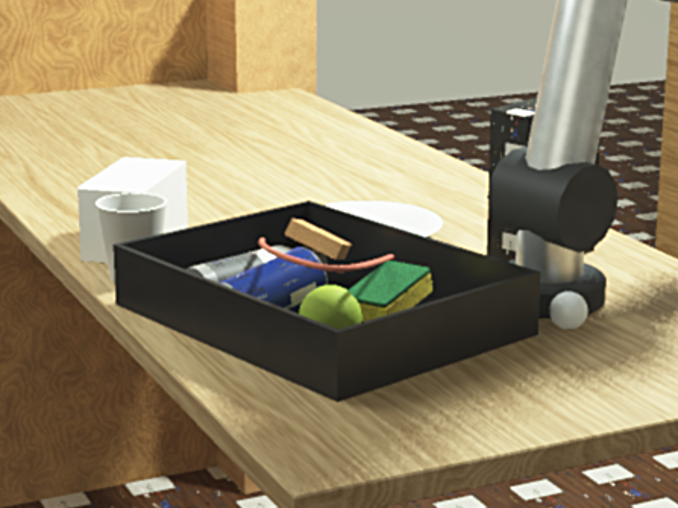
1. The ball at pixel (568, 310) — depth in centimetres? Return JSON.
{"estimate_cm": 180}
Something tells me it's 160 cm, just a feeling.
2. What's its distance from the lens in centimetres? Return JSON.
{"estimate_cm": 180}
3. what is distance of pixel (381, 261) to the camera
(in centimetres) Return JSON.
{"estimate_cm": 183}
